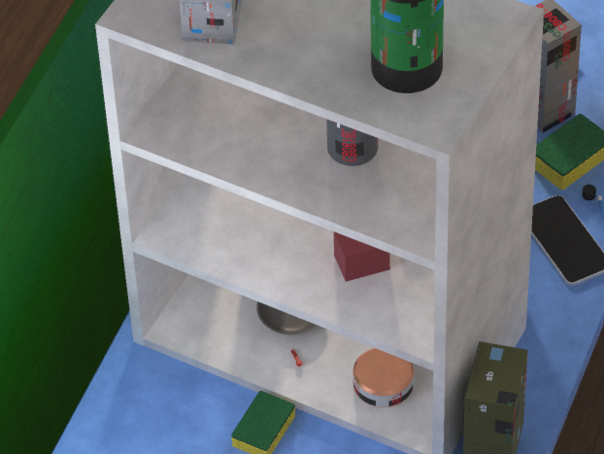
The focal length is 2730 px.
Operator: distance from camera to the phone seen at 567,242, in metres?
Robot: ~4 meters
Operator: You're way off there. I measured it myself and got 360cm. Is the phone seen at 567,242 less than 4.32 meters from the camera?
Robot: yes
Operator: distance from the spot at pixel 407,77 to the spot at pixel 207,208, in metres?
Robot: ~0.5 meters
